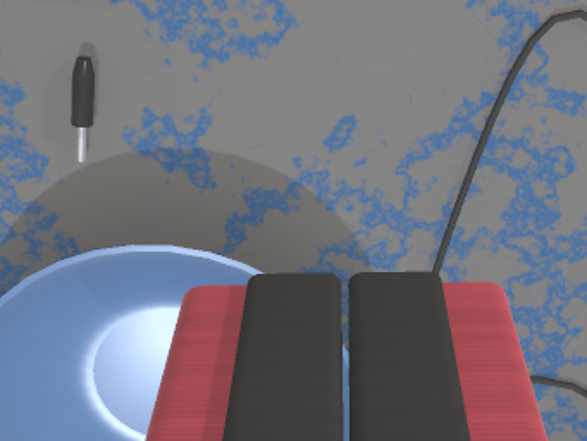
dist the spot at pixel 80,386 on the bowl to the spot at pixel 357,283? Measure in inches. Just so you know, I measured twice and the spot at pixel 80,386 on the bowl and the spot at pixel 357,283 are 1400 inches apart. 1400 inches can't be right. It looks like about 16.4 inches.
